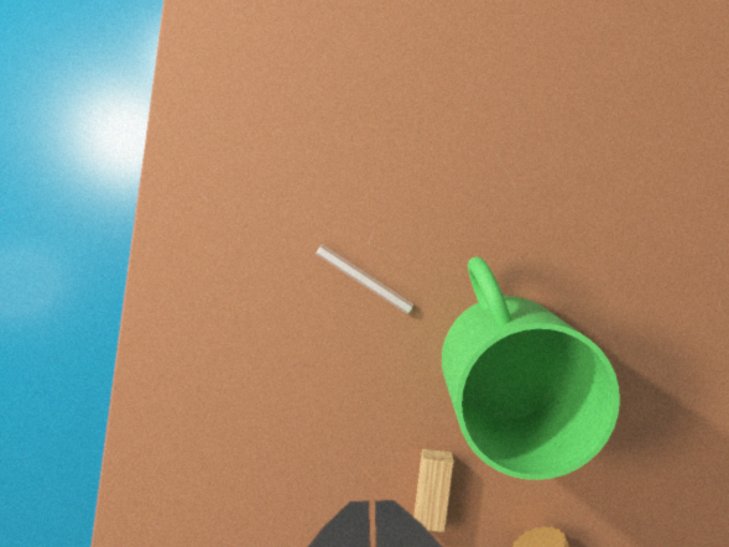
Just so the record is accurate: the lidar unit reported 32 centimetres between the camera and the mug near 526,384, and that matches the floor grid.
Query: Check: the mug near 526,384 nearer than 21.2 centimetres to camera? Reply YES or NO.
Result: NO
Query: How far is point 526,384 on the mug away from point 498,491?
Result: 6.2 centimetres
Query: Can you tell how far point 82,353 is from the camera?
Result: 89.8 centimetres
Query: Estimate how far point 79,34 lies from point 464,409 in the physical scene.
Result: 79.2 centimetres
